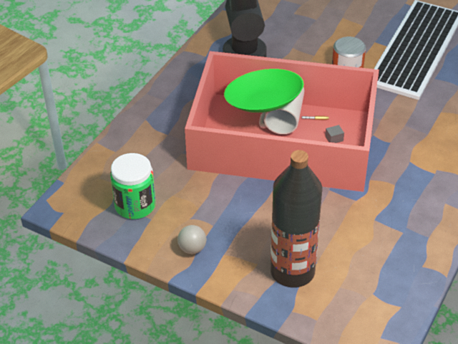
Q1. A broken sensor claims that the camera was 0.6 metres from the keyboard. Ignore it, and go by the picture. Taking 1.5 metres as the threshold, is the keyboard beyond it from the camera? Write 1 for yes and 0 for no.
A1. 1

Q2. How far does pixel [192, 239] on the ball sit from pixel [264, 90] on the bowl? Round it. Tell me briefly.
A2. approx 0.4 metres

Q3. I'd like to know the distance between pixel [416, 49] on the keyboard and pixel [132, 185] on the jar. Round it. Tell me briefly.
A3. Around 0.8 metres.

